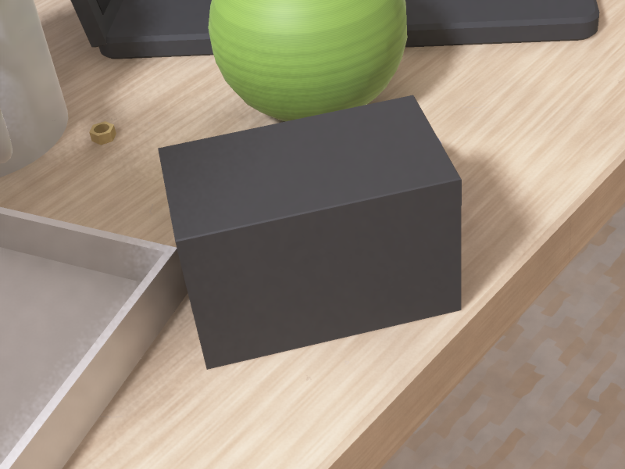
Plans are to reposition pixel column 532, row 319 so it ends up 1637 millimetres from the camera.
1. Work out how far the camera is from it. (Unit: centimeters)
146 centimetres
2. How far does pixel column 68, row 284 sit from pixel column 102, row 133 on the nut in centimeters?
9.3 centimetres
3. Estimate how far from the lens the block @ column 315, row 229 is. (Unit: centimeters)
30.3 centimetres
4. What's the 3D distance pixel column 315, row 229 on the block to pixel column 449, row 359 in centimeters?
7.2 centimetres
